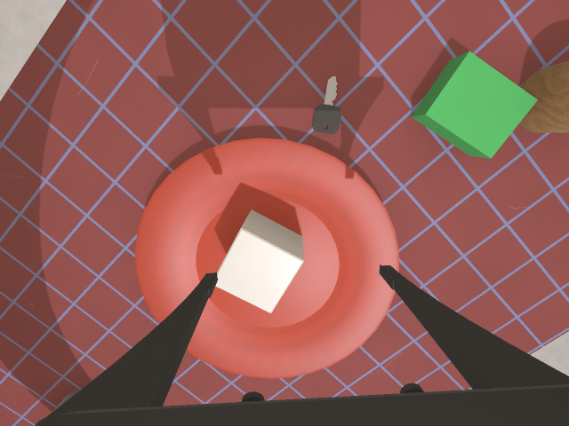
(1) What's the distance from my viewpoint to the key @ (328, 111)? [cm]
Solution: The key @ (328, 111) sits 21.3 cm from the camera.
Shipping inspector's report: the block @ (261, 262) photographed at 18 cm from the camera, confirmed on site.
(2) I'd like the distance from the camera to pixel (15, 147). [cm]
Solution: The distance from the camera to pixel (15, 147) is 21.5 cm.
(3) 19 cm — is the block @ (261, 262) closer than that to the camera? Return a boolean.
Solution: True
